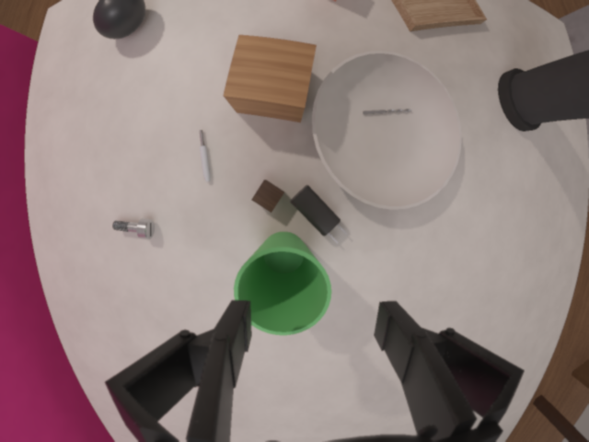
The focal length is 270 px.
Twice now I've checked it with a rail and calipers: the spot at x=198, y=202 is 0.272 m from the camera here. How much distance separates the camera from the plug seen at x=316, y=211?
0.253 m
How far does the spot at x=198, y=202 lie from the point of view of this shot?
0.272 m
